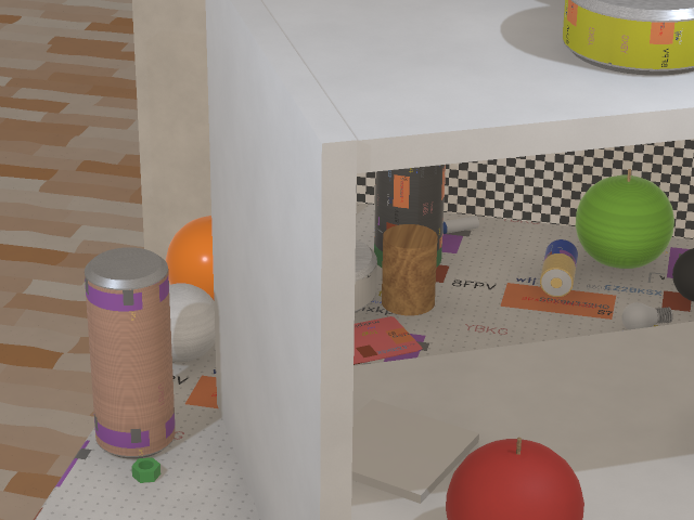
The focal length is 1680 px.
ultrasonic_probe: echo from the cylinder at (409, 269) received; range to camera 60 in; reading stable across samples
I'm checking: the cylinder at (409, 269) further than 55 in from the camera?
yes
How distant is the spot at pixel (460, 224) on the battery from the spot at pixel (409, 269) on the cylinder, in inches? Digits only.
7
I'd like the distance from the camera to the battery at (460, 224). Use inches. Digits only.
67
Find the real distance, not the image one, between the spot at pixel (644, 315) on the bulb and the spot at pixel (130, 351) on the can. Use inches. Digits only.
19
